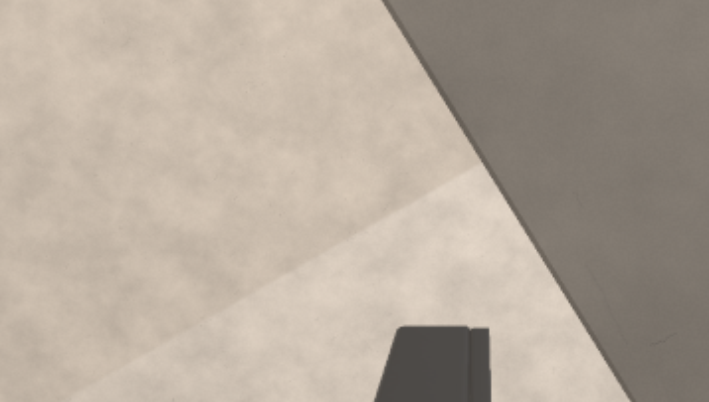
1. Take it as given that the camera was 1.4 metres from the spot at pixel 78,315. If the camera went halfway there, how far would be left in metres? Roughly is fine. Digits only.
0.7
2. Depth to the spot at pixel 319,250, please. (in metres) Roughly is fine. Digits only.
1.31
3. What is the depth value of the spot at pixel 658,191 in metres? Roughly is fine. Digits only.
0.31
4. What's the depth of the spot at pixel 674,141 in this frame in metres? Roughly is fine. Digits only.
0.3
